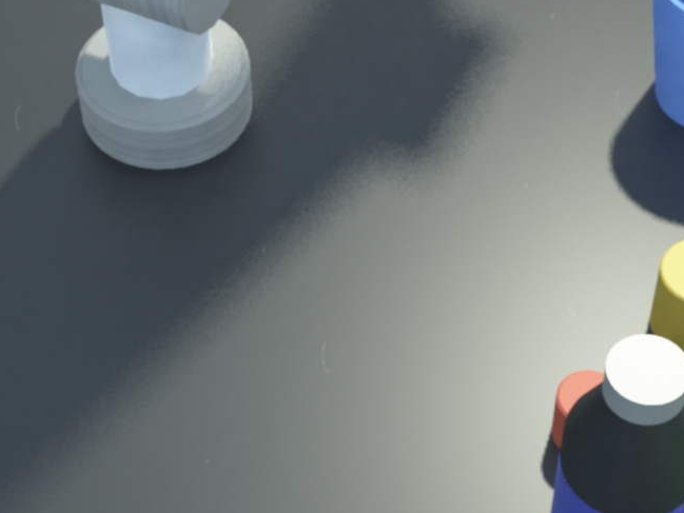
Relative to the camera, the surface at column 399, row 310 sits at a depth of 85.3 cm.
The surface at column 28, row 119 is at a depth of 92.9 cm.
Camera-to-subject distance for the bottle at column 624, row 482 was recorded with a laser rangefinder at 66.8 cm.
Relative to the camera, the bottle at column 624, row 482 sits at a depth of 66.8 cm.
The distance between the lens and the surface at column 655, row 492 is 66.9 cm.
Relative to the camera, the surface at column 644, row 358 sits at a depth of 65.4 cm.
